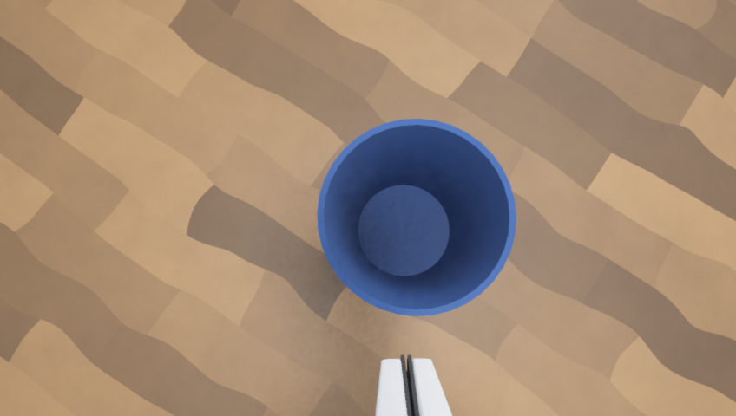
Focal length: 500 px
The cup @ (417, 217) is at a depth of 31 cm.
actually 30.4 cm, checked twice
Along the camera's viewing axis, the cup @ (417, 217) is 30.4 cm out.
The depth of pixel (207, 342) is 29.9 cm.
